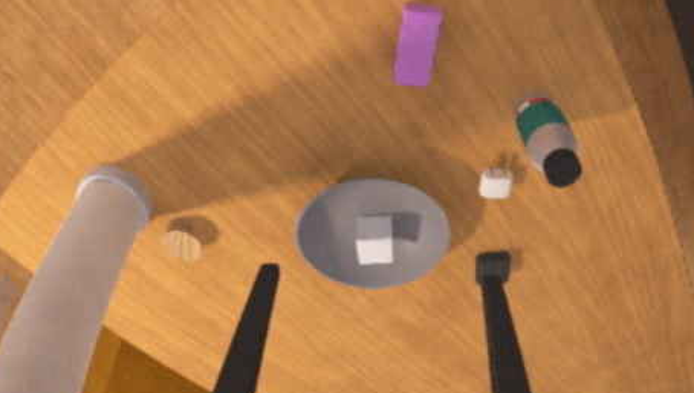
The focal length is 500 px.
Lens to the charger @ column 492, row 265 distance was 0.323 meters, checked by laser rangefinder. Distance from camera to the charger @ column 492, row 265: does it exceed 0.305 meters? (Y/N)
Y.

